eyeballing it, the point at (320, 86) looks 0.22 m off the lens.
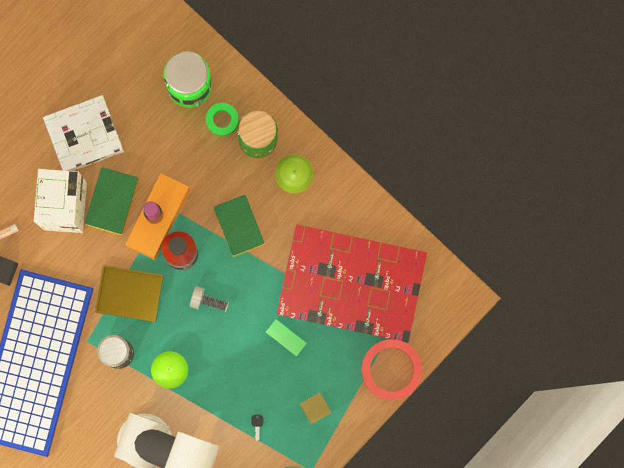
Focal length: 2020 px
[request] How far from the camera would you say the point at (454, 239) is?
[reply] Looks like 4.42 m.
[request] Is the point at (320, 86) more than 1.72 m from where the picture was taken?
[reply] Yes.
